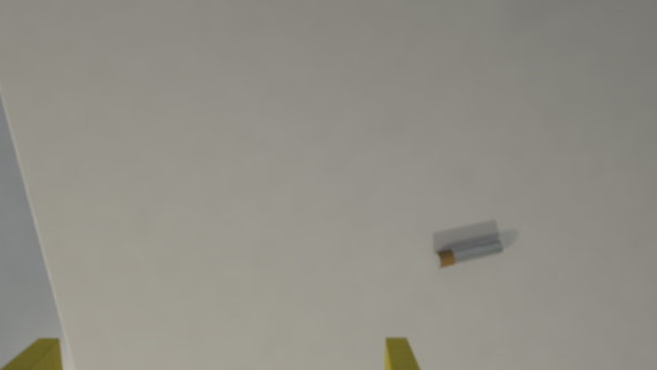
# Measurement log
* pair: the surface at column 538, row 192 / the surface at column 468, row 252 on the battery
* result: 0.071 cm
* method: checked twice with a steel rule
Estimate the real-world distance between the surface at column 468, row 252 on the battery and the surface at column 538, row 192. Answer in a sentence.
Roughly 0.071 m. The 0.071 cm figure must have the wrong number or unit.
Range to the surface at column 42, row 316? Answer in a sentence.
Its depth is about 1.046 m.
